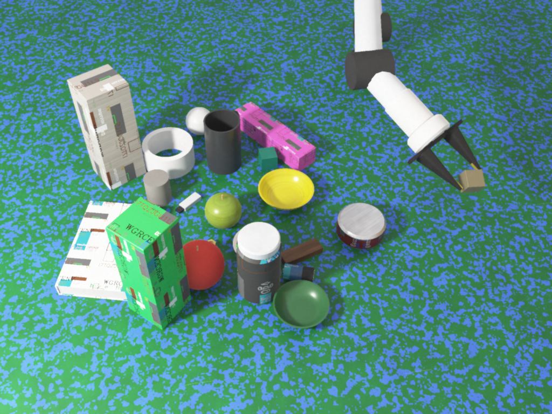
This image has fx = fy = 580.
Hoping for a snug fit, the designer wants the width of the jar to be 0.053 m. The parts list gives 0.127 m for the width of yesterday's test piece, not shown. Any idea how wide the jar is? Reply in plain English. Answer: My estimate is 0.064 m.
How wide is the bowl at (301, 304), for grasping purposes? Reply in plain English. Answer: Probably around 0.088 m.
